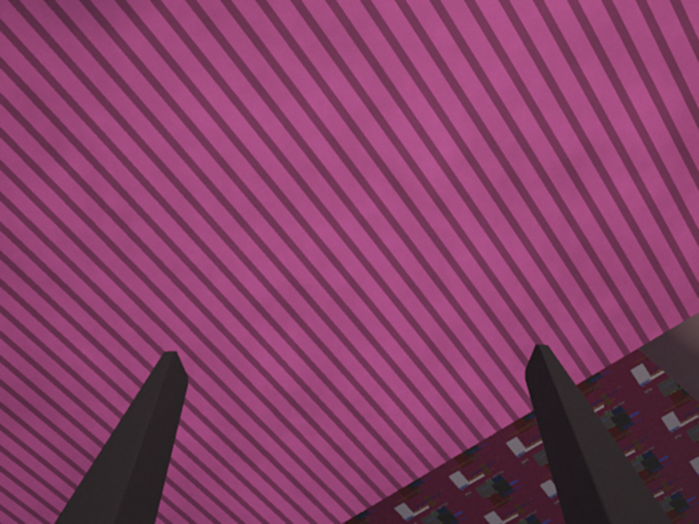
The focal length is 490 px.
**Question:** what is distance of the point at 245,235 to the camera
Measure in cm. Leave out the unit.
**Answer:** 33.9

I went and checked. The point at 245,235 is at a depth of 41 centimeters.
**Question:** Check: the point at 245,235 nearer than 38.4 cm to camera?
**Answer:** No.

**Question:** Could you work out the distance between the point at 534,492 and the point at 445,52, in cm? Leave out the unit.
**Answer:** 207.4

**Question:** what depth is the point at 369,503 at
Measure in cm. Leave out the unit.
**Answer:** 51.3

